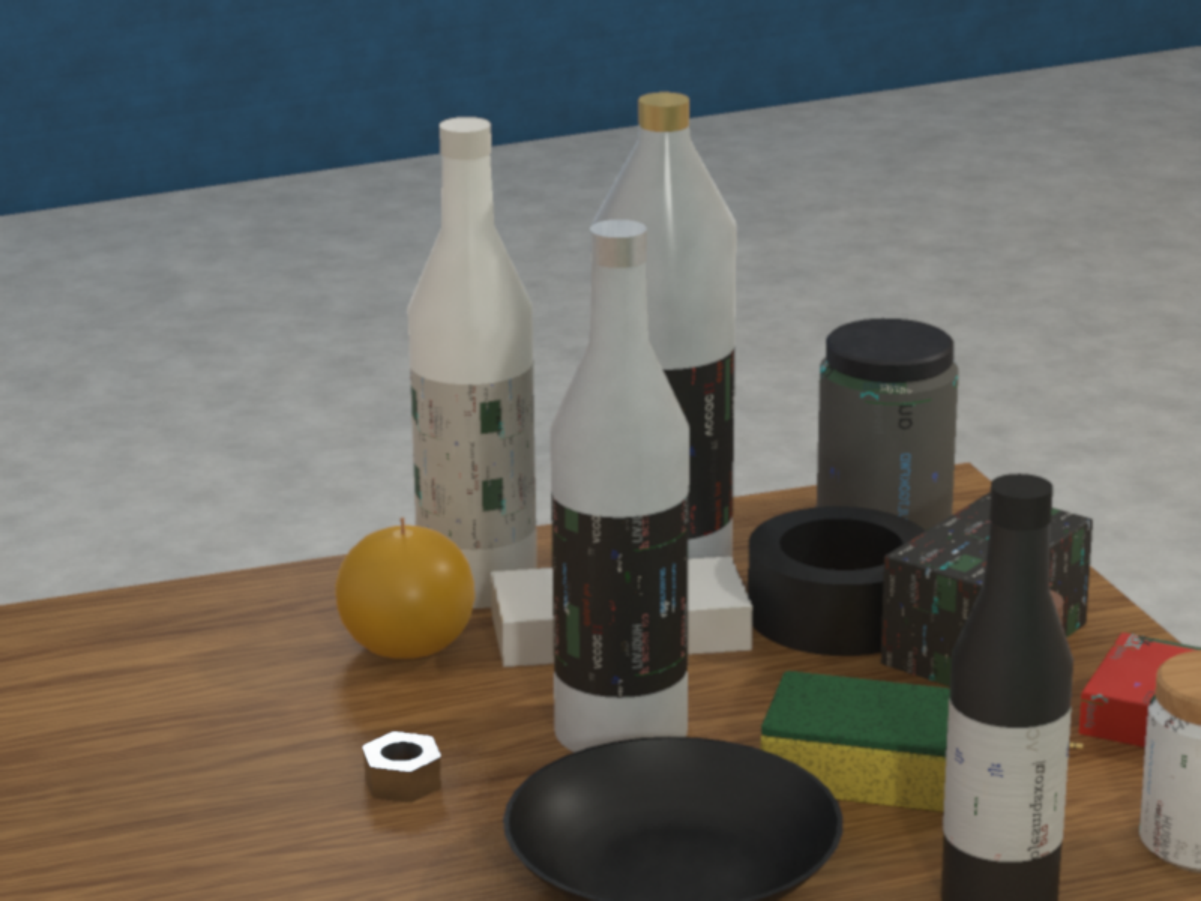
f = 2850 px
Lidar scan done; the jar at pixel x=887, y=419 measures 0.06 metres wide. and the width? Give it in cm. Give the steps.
True size = 6.0 cm (as stated)
No estimate is needed, so the answer is 6.0 cm.
